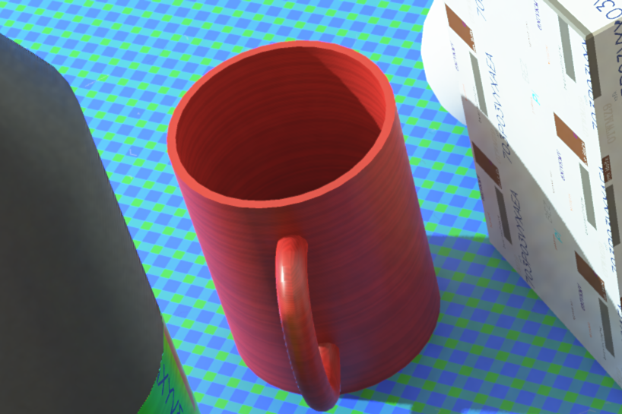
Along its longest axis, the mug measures 4.8 inches.
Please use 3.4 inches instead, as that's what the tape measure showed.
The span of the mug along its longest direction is 3.4 inches.
